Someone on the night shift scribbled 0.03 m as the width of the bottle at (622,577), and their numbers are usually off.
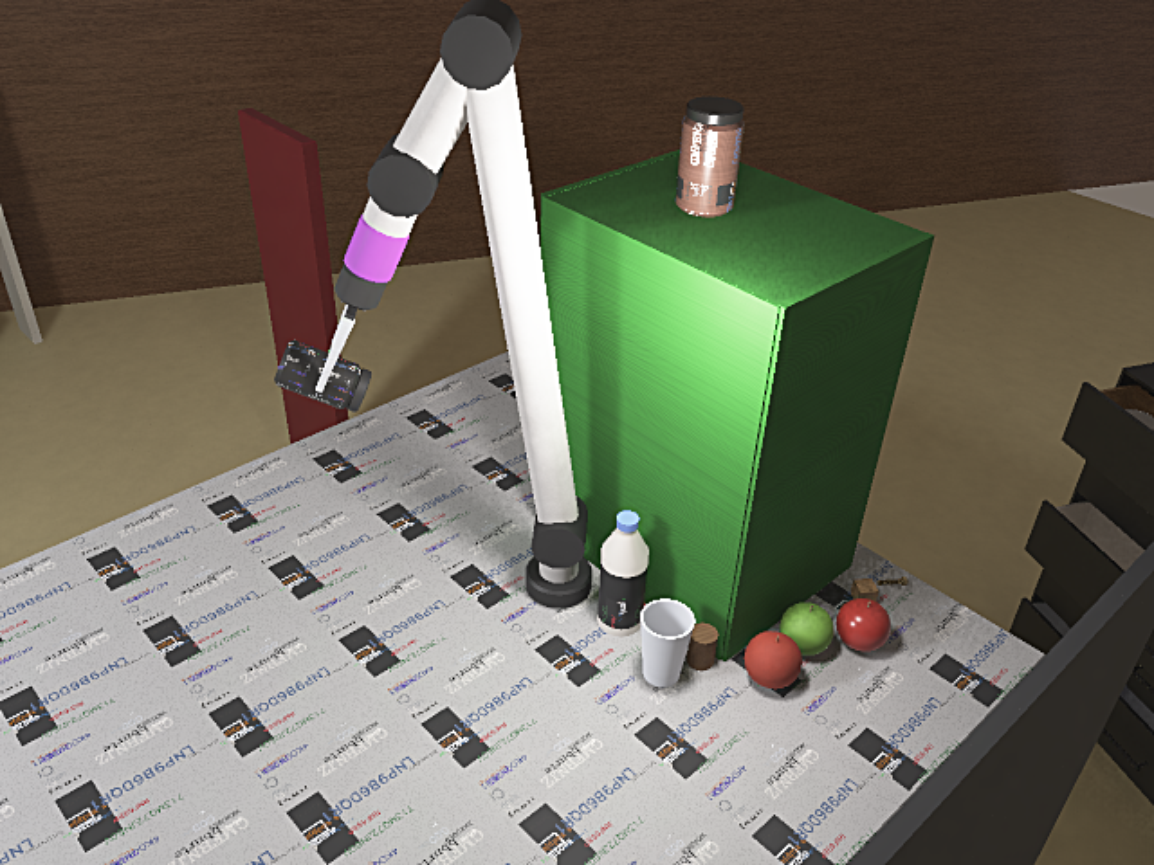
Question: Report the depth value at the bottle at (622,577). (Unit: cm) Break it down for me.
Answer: Actual size ≈ 6.2 cm
Opposite edges: (601, 571), (646, 574)
Size in pixels = √((646 − 601)² + (574 − 571)²) = 45 px
Focal length ≈ 1030 px
Distance = focal length × actual size ÷ size in pixels = 1030 × 6.2 ÷ 45 = 141.9 cm
